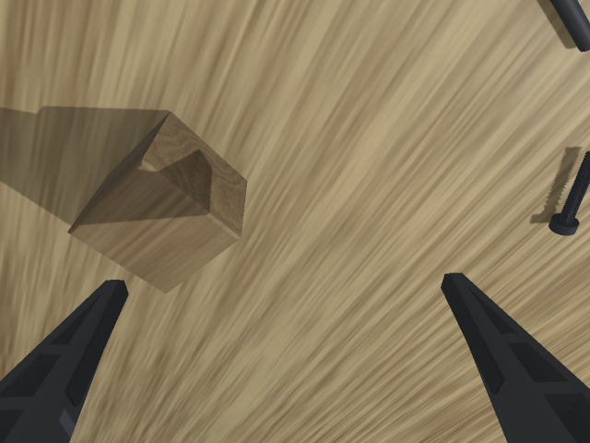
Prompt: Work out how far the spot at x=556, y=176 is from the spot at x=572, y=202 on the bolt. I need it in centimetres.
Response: roughly 1.4 cm

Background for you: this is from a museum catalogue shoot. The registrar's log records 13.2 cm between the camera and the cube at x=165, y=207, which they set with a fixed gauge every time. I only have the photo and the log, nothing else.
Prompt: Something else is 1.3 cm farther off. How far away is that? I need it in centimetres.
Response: 14.5 cm

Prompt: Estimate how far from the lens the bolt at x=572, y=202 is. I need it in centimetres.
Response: roughly 18.4 cm

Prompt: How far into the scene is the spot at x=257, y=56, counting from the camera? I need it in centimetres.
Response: roughly 14.6 cm

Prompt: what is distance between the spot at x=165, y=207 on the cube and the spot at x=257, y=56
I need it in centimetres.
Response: roughly 6.7 cm

